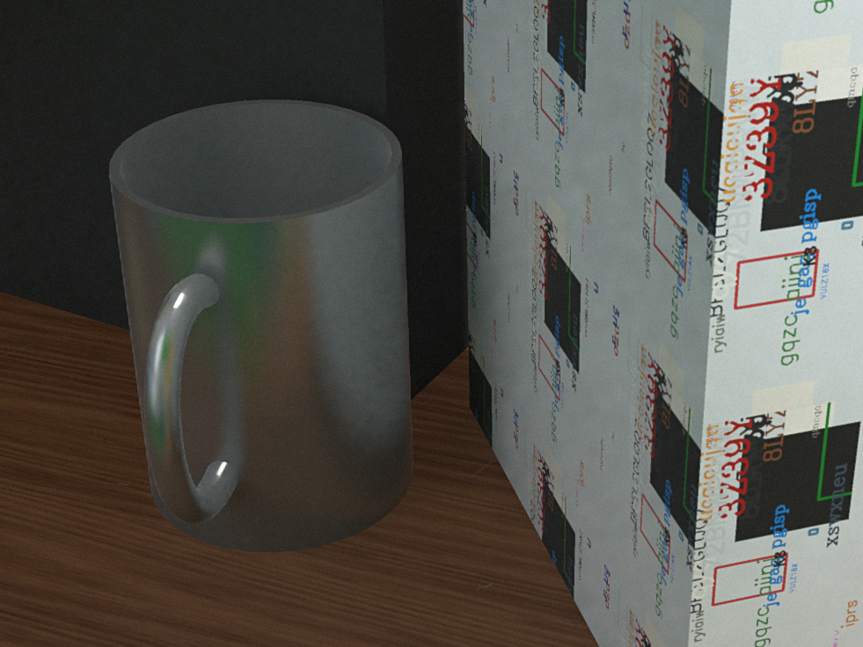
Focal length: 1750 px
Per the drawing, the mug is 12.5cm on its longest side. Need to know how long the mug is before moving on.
12.5cm
